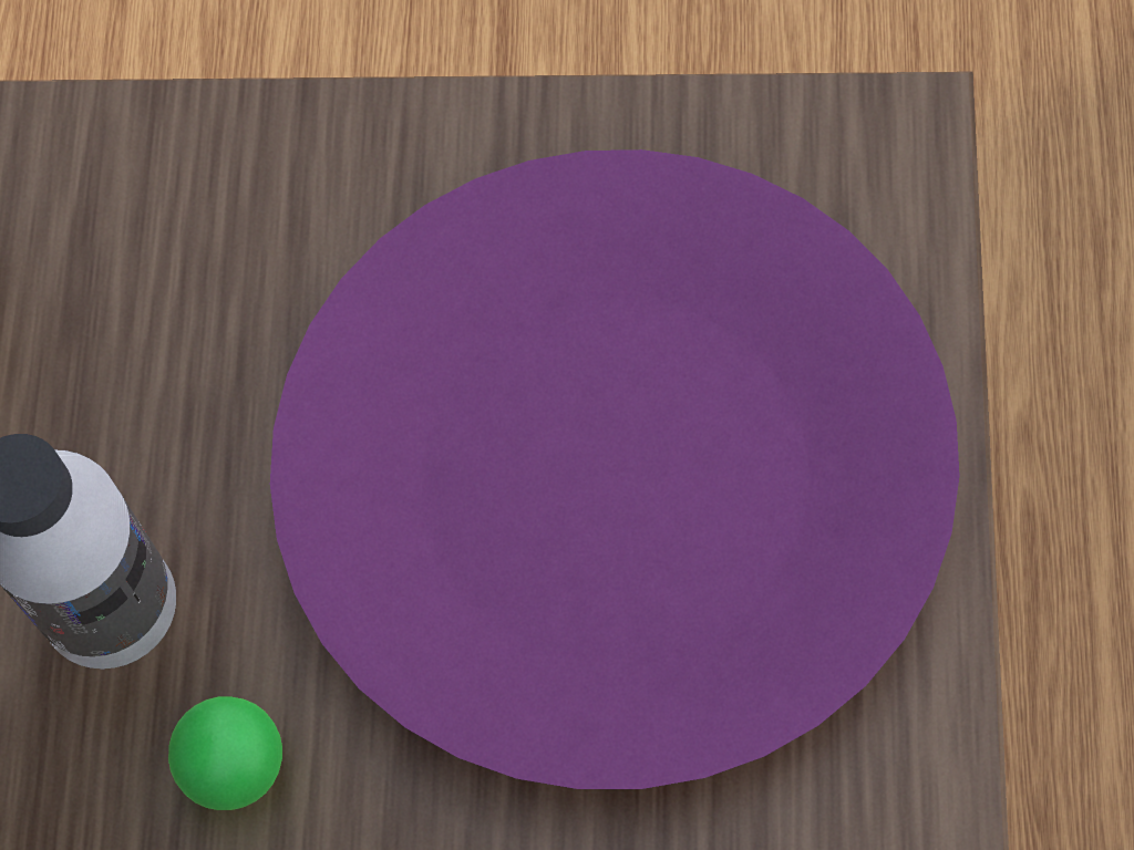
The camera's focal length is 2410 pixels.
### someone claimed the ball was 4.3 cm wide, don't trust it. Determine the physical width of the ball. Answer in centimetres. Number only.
3.8

